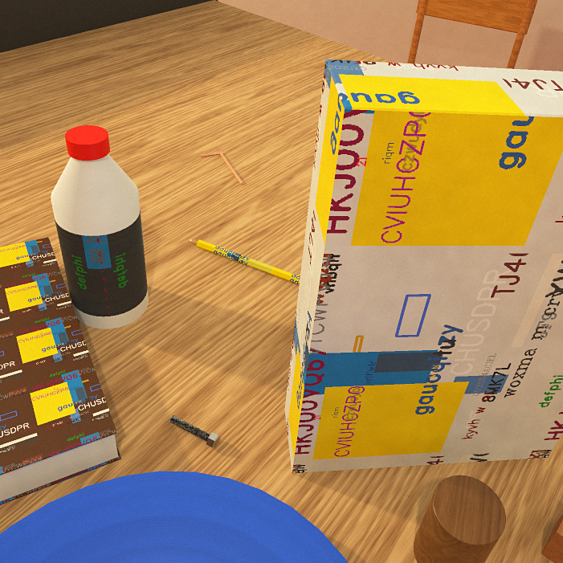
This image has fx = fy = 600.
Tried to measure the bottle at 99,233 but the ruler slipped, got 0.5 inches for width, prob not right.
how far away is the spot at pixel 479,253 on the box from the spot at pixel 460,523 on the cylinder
Roughly 6.4 inches.
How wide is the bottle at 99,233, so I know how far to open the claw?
Roughly 2.5 inches.
